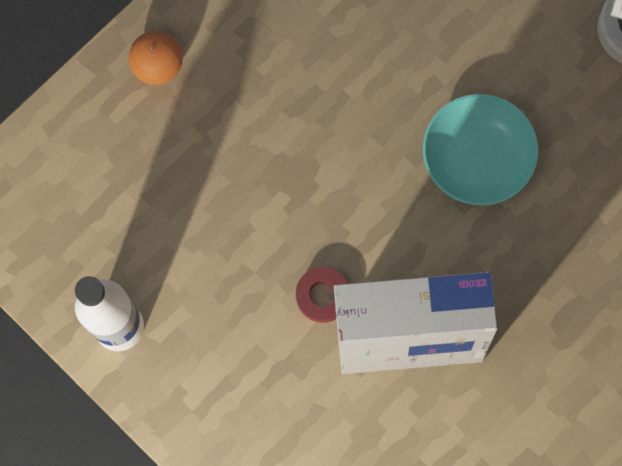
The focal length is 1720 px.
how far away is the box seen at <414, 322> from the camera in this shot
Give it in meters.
around 1.81 meters
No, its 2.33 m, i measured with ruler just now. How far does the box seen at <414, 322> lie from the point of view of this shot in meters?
2.33 meters
